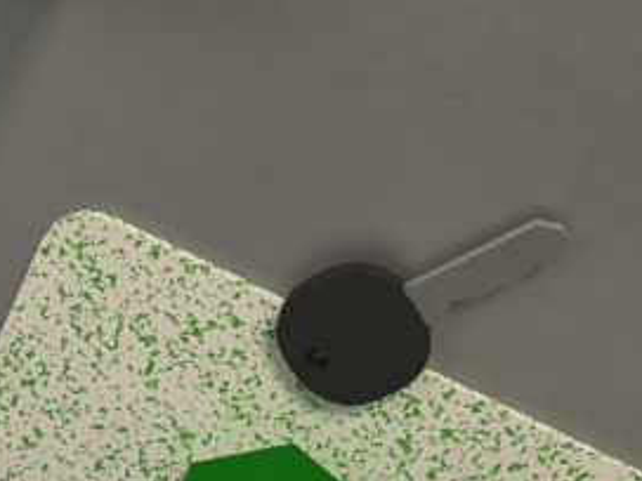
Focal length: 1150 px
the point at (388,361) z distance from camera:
18.3 cm
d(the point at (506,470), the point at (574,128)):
6.2 cm
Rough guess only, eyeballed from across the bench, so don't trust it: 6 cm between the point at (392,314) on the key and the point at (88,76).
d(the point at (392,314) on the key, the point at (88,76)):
5.8 cm
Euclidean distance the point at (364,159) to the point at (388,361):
3.3 cm
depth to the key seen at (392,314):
17.9 cm
